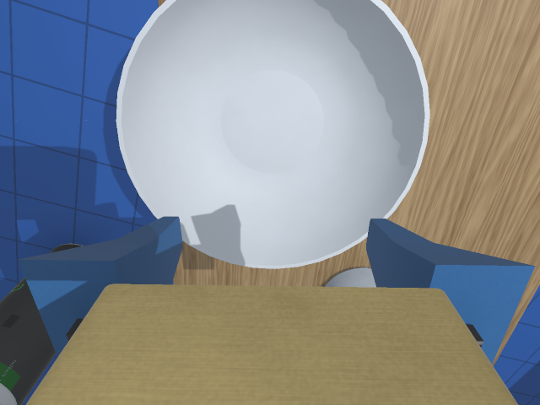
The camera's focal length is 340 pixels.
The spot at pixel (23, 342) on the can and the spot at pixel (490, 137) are 36 cm apart.
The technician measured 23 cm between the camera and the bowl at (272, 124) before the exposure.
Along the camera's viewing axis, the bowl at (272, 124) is 23 cm out.
